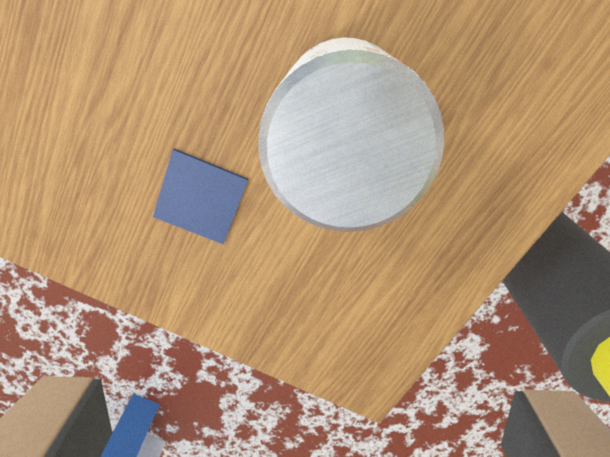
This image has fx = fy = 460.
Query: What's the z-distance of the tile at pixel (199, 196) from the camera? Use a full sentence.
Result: The tile at pixel (199, 196) is at a depth of 12 in.
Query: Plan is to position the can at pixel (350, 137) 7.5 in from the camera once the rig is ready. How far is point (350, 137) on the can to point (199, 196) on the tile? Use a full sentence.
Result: Taking depth into account, point (350, 137) on the can and point (199, 196) on the tile are 6.2 in apart.
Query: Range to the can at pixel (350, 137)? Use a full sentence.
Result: The z-distance from the camera to the can at pixel (350, 137) is 7 in.
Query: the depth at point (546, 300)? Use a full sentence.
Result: The camera sees point (546, 300) at a depth of 14.2 in.
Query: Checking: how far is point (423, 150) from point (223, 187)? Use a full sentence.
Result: The segment joining point (423, 150) and point (223, 187) has a length of 6.3 in.
